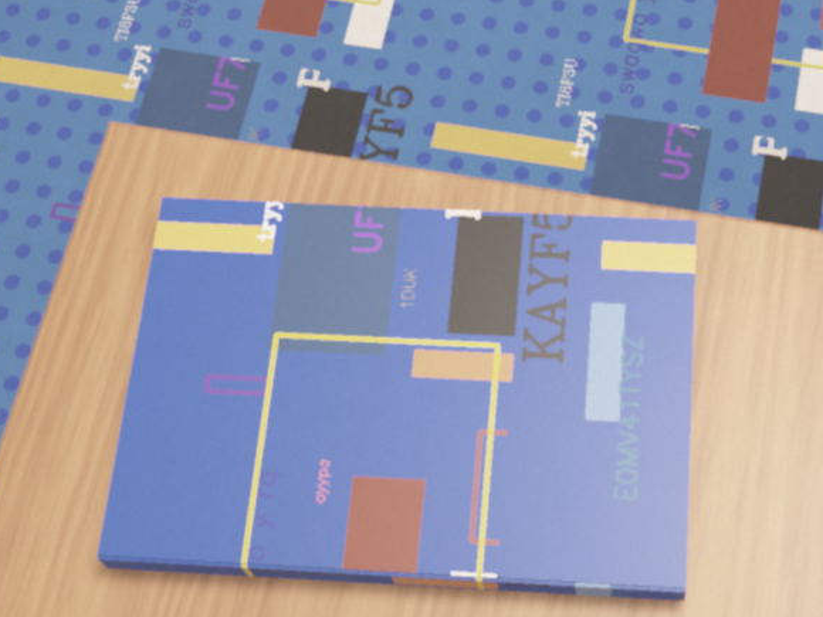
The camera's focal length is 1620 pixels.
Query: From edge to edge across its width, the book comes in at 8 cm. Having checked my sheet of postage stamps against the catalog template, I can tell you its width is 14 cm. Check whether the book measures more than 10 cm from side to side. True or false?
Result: False
